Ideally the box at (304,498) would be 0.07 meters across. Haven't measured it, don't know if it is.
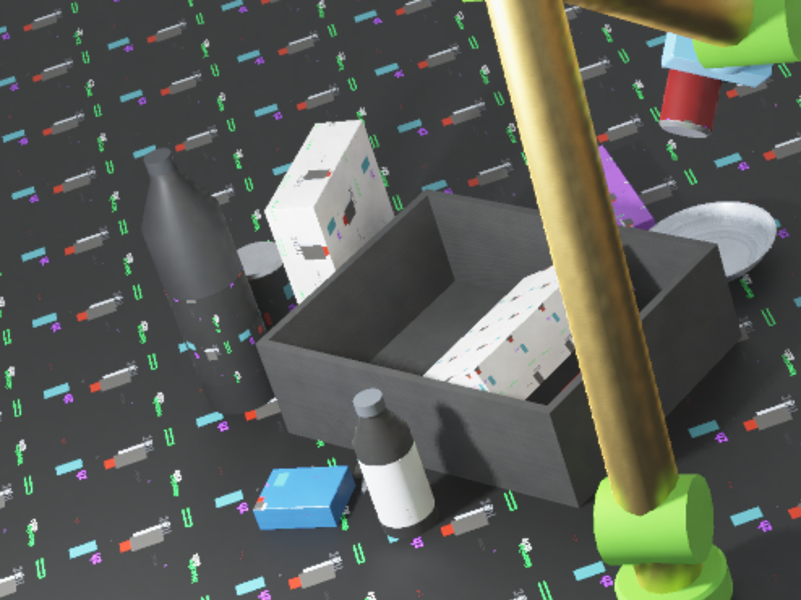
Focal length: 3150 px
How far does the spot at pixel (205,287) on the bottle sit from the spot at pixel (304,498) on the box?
~0.27 meters
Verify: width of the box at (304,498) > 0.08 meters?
Yep
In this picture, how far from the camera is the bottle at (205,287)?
~3.36 meters
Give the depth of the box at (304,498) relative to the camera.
~3.24 meters
